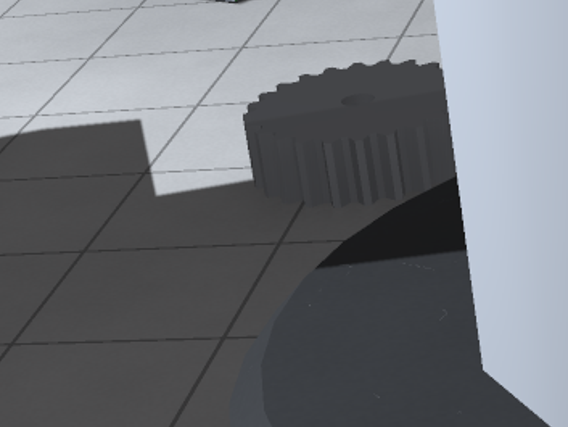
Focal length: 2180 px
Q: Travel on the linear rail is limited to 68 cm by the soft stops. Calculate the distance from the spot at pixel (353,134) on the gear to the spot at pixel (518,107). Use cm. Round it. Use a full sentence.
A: Going straight from the spot at pixel (353,134) on the gear to the spot at pixel (518,107) covers 16 cm.
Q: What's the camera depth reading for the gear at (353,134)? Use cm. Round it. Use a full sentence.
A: Seen from the camera, the gear at (353,134) lies at a depth of 36 cm.
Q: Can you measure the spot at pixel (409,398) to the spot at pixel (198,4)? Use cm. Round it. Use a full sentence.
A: Measured point to point, the spot at pixel (409,398) and the spot at pixel (198,4) are 27 cm apart.
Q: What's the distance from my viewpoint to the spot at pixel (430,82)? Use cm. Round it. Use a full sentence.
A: The depth at the spot at pixel (430,82) is 37 cm.
